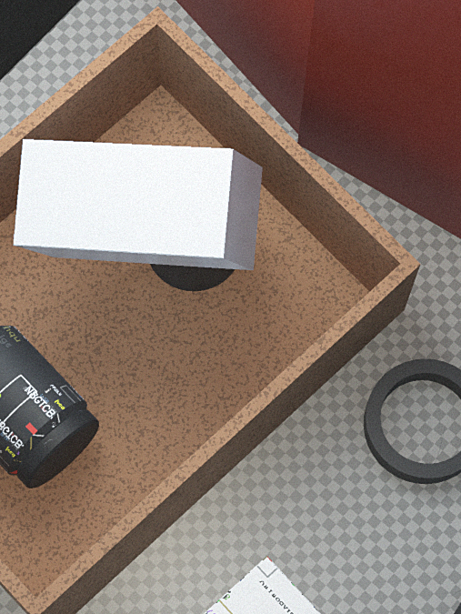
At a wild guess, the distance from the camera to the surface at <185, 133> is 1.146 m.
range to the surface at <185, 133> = 1.537 m.
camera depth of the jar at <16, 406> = 1.377 m.
